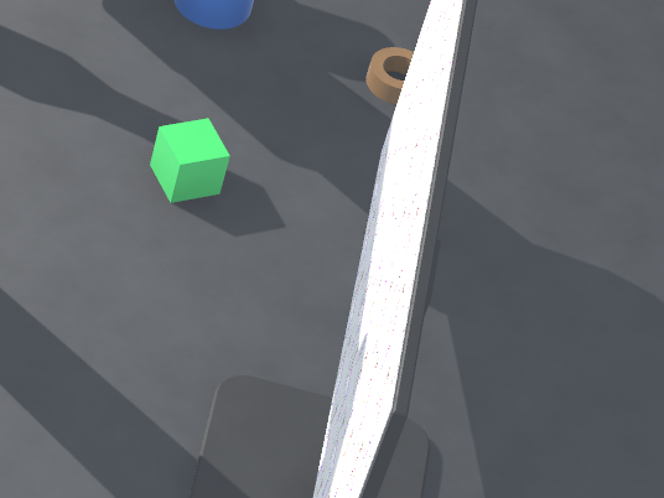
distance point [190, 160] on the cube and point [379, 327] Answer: Just about 51 centimetres.
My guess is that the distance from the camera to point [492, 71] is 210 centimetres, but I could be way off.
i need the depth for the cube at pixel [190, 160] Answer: Around 204 centimetres.
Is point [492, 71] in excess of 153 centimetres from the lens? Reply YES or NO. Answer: YES
